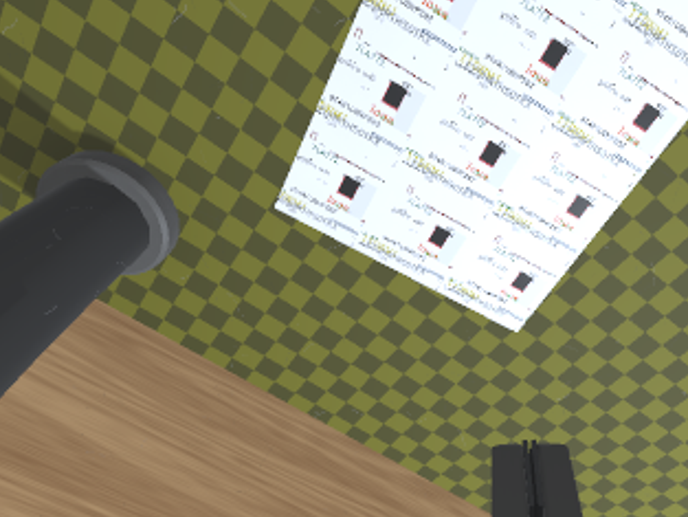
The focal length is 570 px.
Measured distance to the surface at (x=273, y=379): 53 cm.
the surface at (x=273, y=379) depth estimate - 53 cm
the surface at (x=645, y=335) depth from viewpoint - 42.1 cm
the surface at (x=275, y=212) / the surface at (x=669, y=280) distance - 29.9 cm
